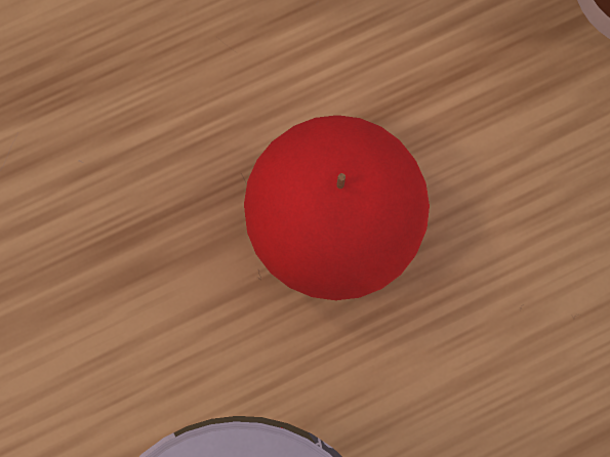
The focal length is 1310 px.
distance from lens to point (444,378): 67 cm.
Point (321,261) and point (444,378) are 11 cm apart.
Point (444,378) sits 67 cm from the camera.
